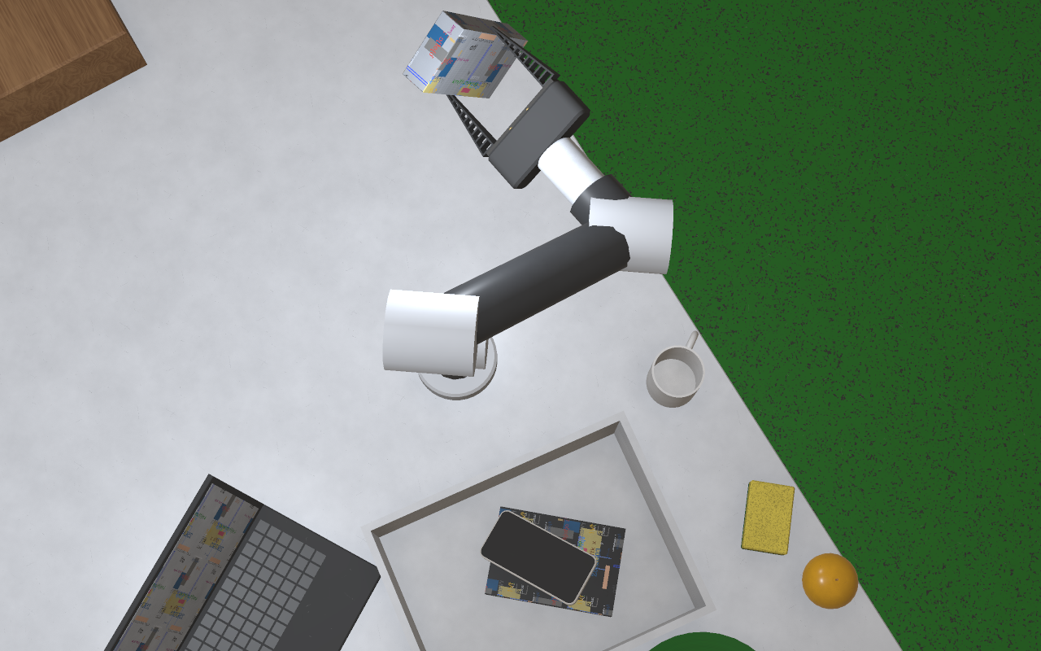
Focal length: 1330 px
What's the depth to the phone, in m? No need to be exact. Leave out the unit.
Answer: 1.9
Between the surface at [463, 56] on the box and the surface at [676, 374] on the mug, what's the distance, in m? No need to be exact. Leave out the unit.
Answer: 0.6
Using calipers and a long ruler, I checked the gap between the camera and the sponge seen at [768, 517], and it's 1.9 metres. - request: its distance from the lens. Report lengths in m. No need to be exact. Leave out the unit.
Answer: 1.9
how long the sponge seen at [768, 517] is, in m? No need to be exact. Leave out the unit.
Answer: 0.1
